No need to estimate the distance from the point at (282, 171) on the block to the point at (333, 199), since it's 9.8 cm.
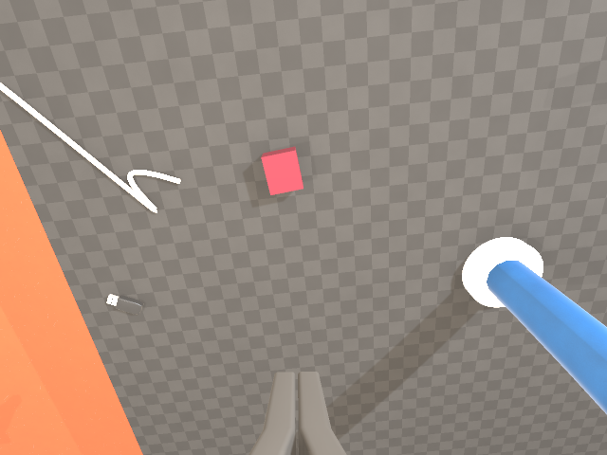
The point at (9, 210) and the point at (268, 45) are 169.2 cm apart.
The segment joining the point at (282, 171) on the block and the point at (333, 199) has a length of 9.8 cm.
